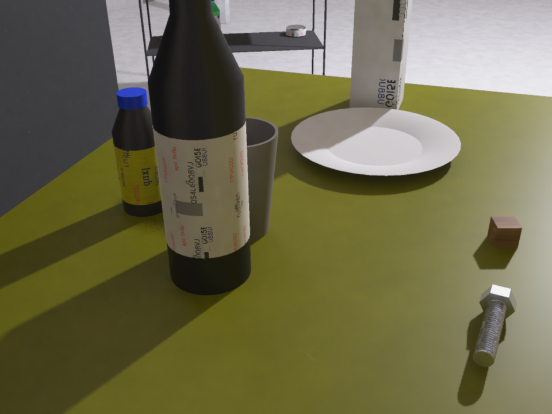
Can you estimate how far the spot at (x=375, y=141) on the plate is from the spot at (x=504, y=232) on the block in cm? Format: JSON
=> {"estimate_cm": 26.7}
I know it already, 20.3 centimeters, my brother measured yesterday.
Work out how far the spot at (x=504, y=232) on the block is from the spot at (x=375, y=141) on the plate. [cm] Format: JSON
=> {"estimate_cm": 20.3}
